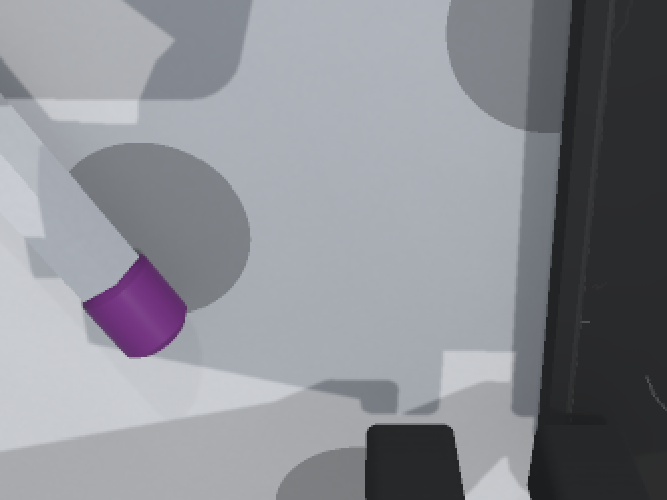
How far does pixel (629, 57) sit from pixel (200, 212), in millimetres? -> 44 mm
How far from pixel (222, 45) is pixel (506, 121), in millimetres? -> 28 mm
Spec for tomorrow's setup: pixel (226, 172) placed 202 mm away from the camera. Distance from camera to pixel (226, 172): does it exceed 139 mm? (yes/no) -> no
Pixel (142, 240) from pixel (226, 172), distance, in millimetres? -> 13 mm
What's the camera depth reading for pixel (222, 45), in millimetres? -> 86 mm
